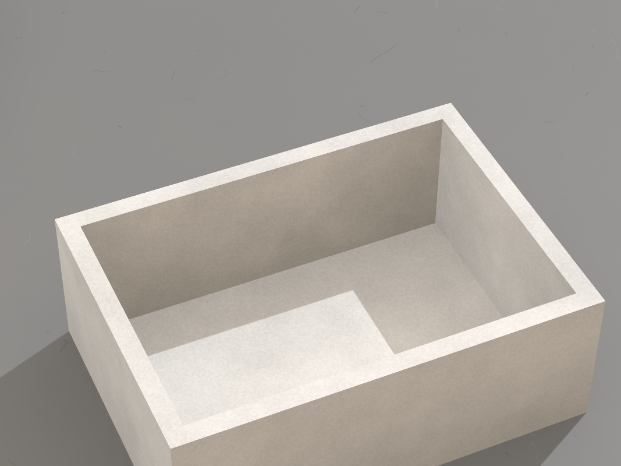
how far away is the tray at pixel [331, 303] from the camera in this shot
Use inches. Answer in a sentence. The distance from the camera to the tray at pixel [331, 303] is 21.3 inches.
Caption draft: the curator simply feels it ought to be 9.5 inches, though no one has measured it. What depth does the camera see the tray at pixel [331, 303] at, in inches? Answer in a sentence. In camera coordinates, the tray at pixel [331, 303] has a depth of 21.3 inches.
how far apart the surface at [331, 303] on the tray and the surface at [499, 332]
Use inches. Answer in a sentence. The distance from the surface at [331, 303] on the tray to the surface at [499, 332] is 3.1 inches.
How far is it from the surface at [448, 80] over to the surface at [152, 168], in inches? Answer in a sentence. Measured in 3D, the distance from the surface at [448, 80] to the surface at [152, 168] is 4.2 inches.
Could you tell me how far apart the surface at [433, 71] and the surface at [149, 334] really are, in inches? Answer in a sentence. A straight line from the surface at [433, 71] to the surface at [149, 334] would be 6 inches long.
